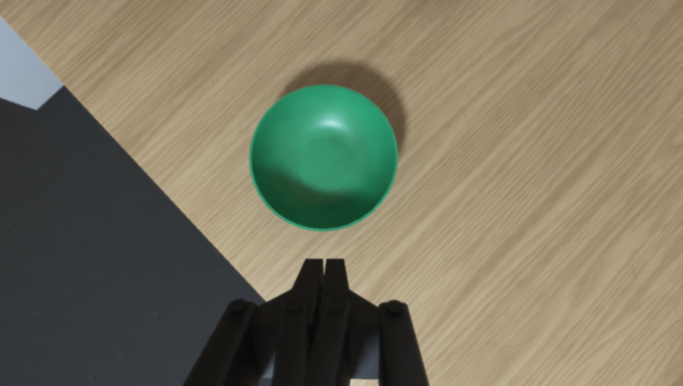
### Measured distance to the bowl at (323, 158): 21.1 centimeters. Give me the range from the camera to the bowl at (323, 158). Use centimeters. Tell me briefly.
That's 21.1 centimeters.

